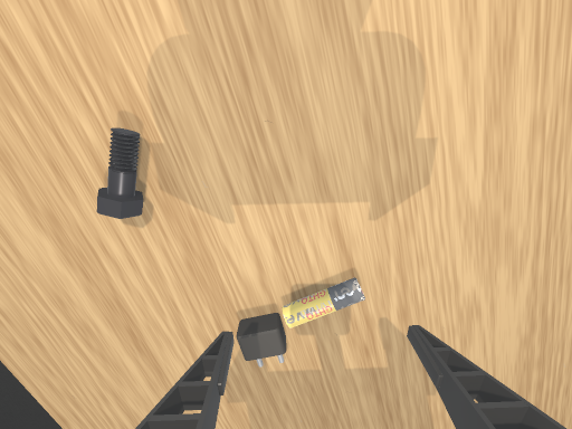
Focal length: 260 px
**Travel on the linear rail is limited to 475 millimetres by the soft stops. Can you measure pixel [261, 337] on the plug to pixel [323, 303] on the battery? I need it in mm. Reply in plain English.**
roughly 56 millimetres

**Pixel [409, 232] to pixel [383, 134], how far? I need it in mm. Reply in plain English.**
Somewhere around 78 millimetres.

